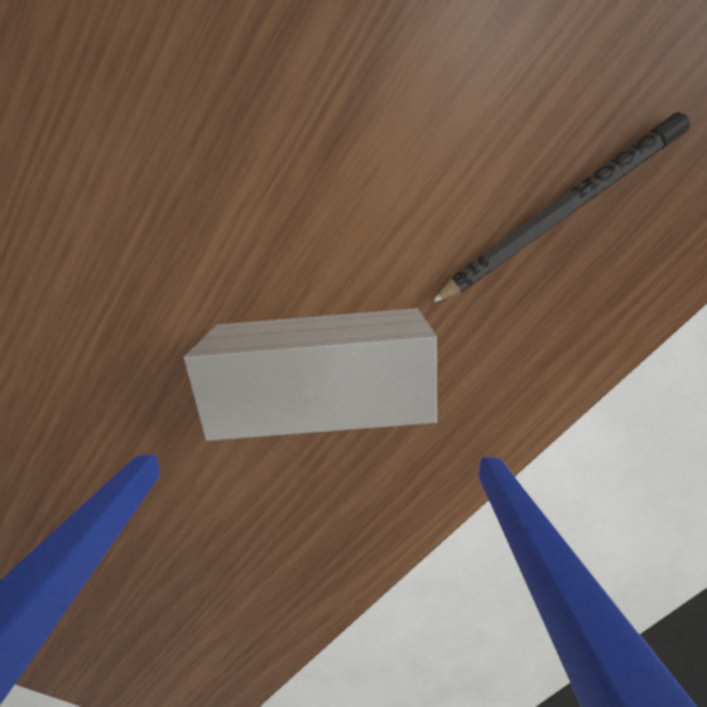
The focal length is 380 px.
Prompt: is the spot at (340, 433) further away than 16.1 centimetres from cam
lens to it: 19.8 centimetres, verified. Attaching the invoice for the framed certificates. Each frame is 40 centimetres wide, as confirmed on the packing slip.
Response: yep

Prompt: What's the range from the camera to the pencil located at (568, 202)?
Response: 15 centimetres

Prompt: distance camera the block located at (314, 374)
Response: 14.1 centimetres

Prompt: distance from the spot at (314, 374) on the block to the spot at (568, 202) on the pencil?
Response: 12.1 centimetres

